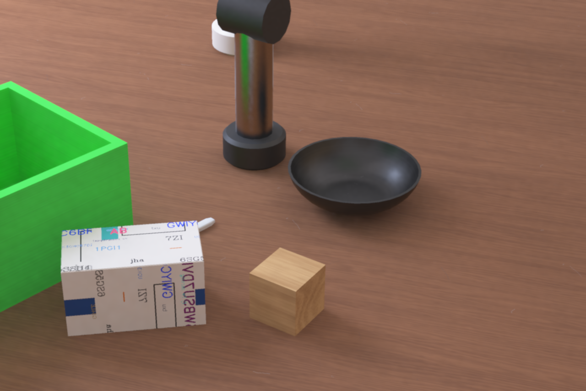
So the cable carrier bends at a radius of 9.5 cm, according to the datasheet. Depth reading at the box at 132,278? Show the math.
True size ≈ 12.8 cm
Edge pixels: (62, 283), (204, 272)
Size in the image = √((204 - 62)² + (283 - 272)²) = 142 px
Focal length ≈ 1120 px
Distance = focal length · true size / size in the image = 1120 · 12.8 / 142 = 101.0 cm
